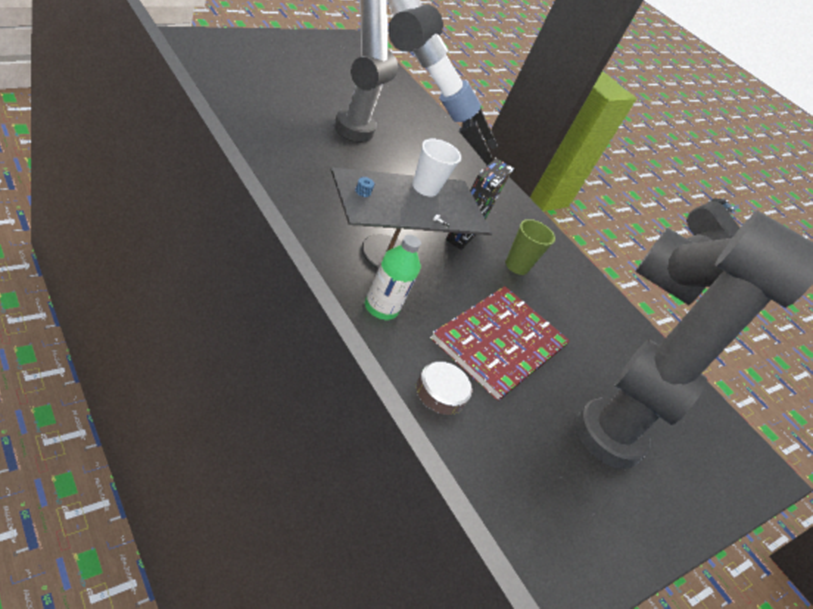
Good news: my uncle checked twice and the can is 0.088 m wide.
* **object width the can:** 0.088 m
